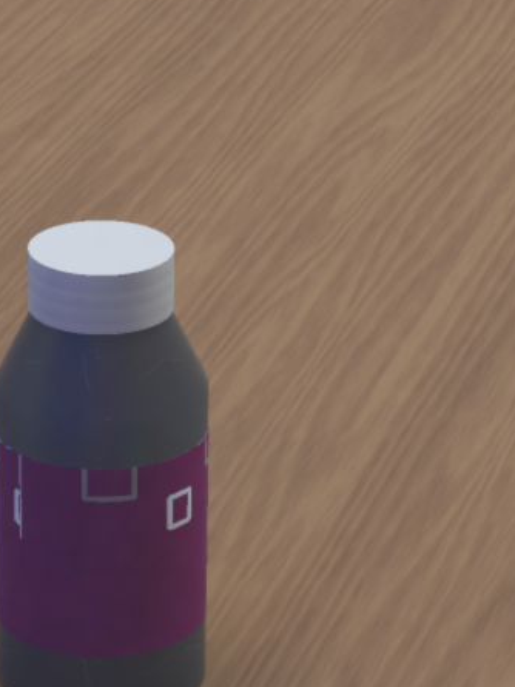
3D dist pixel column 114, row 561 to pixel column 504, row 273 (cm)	27.2
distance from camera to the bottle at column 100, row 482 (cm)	84.6
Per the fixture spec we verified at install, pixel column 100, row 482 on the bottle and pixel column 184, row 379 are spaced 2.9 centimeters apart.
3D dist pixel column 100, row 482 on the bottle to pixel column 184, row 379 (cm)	2.9
